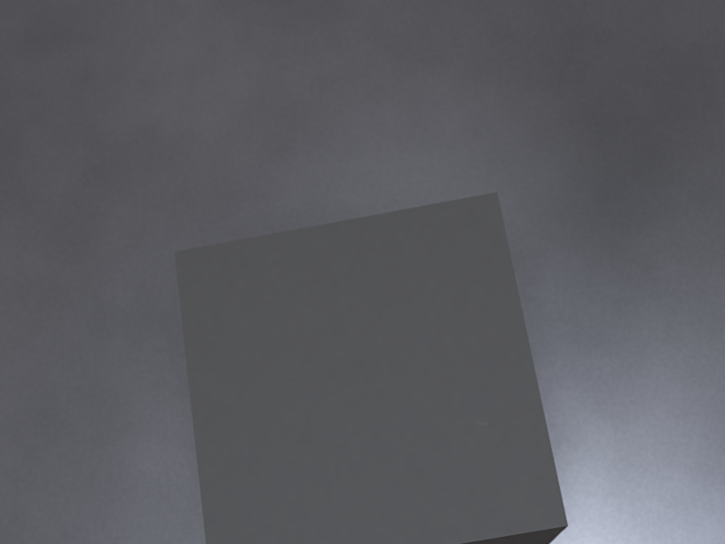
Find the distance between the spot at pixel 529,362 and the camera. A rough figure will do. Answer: 0.18 metres.
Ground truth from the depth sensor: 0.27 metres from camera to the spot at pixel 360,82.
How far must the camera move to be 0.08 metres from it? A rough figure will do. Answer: 0.19 metres.
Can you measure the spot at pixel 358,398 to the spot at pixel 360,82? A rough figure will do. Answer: 0.11 metres.
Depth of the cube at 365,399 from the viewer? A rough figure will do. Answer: 0.18 metres.
